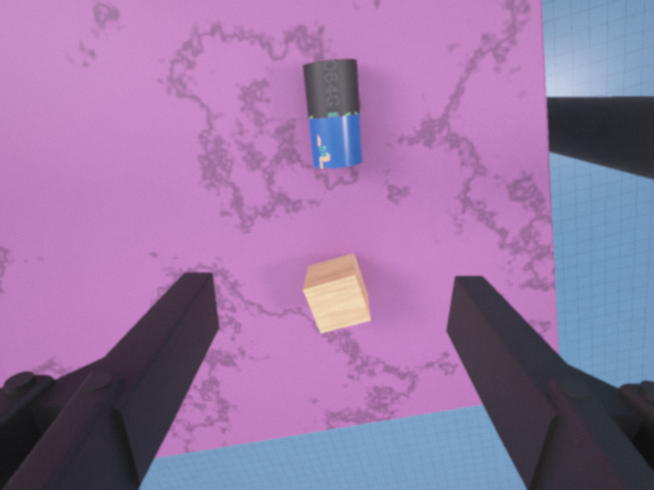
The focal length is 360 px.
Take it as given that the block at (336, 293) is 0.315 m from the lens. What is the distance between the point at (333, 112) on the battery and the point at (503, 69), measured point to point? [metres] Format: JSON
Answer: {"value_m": 0.143}
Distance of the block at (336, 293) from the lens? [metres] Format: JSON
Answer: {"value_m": 0.315}
